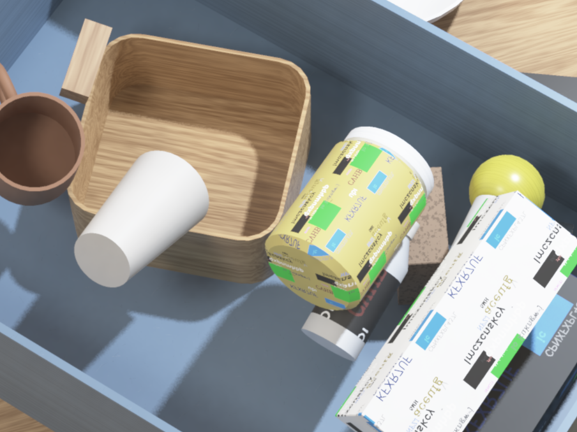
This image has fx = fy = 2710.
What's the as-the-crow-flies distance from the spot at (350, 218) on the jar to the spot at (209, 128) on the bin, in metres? About 0.29 meters, straight-line.
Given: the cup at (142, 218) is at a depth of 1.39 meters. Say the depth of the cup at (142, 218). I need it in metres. The answer is 1.39 meters.
